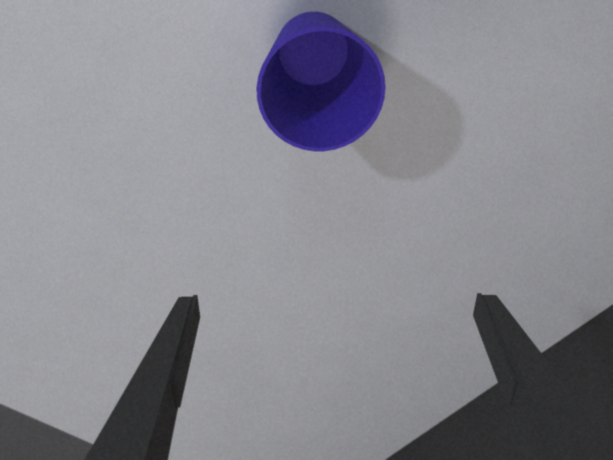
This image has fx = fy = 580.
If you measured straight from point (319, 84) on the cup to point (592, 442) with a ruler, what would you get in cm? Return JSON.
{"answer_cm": 41.2}
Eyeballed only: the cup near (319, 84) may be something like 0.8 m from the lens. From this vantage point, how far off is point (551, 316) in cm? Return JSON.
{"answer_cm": 66.5}
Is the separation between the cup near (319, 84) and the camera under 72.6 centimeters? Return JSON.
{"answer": true}
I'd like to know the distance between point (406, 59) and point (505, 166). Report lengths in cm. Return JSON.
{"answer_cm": 14.8}
